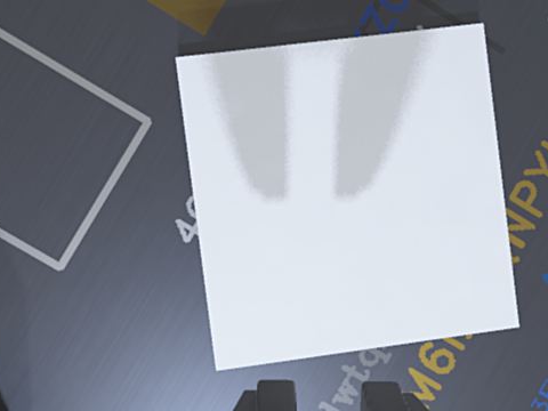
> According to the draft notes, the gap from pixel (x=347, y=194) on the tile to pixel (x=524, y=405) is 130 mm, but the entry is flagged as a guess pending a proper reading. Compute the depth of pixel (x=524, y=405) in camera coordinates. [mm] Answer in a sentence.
The distance between the lens and pixel (x=524, y=405) is 215 mm.
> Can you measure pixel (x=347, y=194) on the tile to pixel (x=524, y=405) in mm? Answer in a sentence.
In the real scene, pixel (x=347, y=194) on the tile and pixel (x=524, y=405) are separated by 94 mm, point to point.
